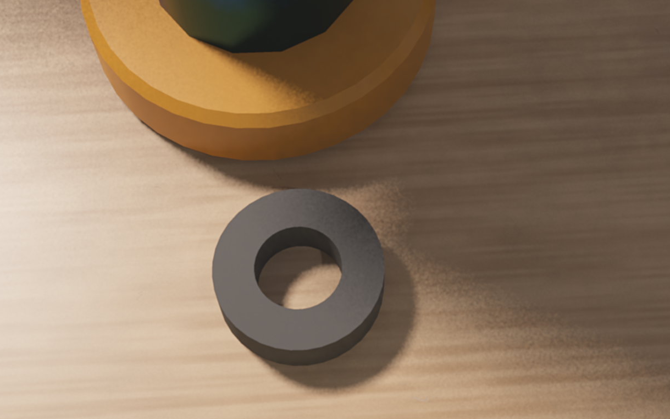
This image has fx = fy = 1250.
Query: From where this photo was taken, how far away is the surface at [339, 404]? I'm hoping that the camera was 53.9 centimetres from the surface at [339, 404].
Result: 45.2 centimetres
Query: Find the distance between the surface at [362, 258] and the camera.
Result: 45.4 centimetres
